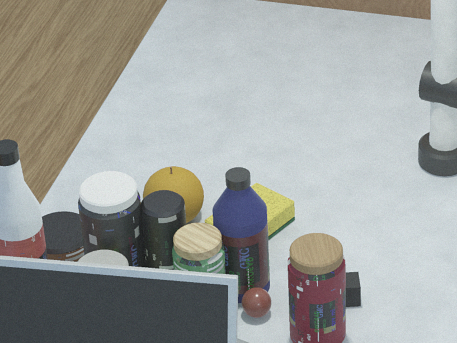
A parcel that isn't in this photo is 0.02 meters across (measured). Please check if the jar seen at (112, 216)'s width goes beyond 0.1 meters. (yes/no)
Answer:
no
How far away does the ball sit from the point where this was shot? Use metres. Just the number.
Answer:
1.91
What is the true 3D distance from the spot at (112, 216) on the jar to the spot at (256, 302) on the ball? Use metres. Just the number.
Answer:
0.2
